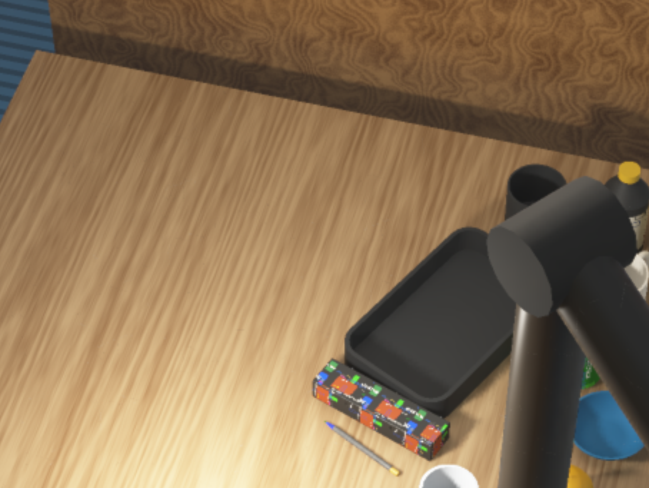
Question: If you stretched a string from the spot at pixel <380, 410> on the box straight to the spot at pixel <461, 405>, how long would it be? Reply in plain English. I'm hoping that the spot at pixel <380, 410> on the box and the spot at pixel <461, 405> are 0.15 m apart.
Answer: 0.12 m

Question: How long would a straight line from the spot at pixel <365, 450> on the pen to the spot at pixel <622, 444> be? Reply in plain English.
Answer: About 0.34 m, straight-line.

